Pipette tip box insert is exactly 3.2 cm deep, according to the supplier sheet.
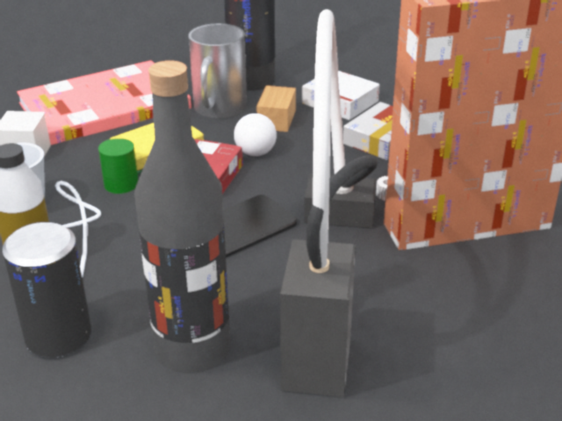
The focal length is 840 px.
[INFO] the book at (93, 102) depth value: 123.3 cm
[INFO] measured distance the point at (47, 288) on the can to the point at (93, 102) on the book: 52.2 cm
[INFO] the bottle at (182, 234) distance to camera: 71 cm
